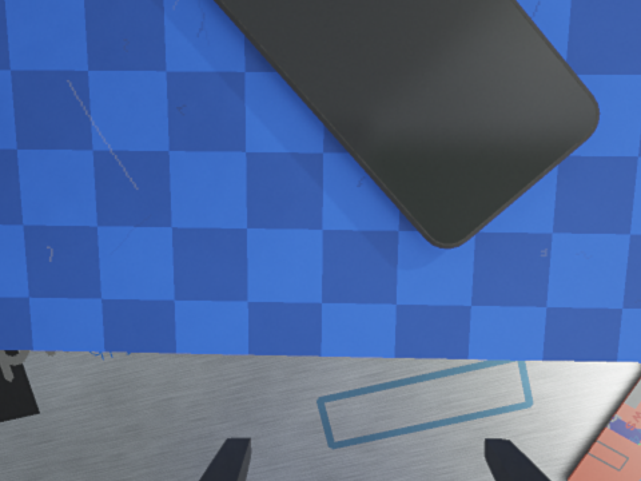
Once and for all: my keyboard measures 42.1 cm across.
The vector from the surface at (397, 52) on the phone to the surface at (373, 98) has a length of 1.5 cm.
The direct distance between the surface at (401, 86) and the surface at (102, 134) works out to 10 cm.
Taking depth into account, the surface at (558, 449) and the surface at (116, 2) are 21.6 cm apart.
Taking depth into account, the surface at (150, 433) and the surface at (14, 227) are 8.8 cm apart.
